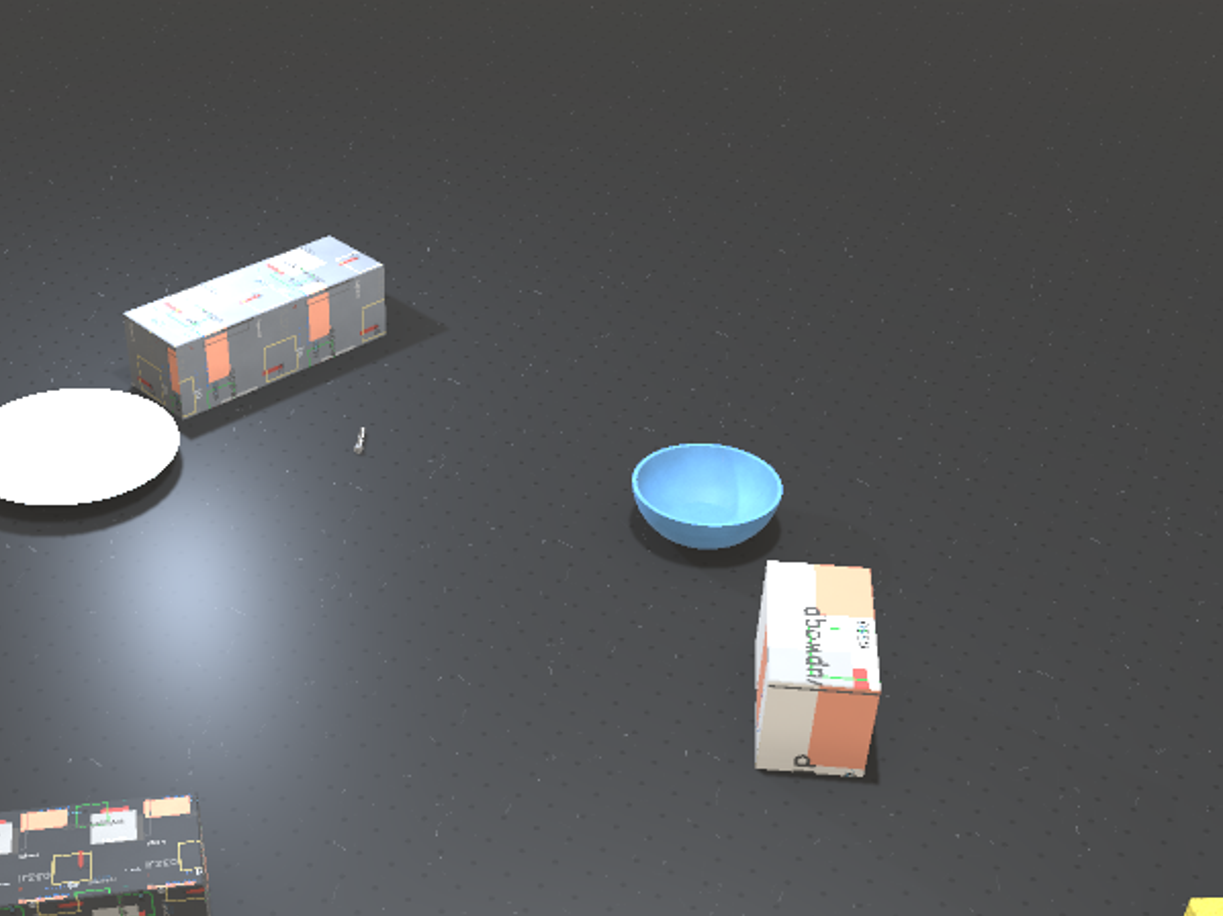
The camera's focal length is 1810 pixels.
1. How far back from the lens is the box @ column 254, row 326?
about 1.39 m
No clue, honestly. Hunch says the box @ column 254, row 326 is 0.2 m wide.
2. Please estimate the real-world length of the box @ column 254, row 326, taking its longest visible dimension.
about 0.22 m
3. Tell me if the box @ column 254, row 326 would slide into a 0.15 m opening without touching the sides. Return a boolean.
true
